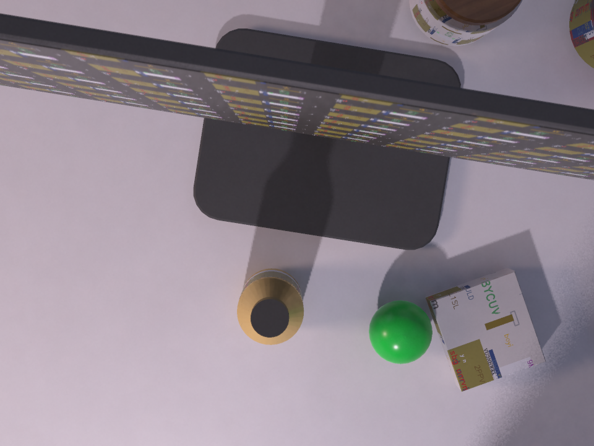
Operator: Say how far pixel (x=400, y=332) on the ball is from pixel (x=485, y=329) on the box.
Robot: 81 millimetres.
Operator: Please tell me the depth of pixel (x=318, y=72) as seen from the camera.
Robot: 328 millimetres.
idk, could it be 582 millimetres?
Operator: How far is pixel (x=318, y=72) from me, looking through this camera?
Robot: 328 millimetres.
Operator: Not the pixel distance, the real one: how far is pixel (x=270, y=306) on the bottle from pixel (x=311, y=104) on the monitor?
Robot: 338 millimetres.
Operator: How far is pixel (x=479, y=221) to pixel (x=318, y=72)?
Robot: 530 millimetres.
